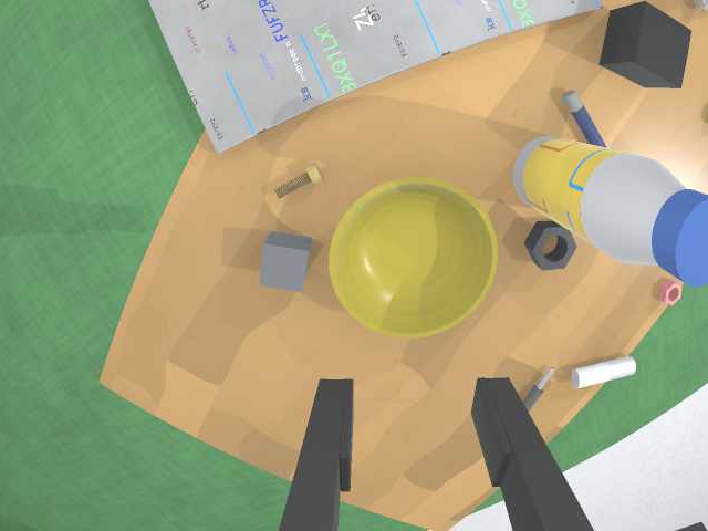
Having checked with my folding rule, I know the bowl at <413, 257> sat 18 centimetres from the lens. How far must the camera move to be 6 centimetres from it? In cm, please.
12 centimetres
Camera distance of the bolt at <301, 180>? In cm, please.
16.5 centimetres
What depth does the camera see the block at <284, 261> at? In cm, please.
16.4 centimetres
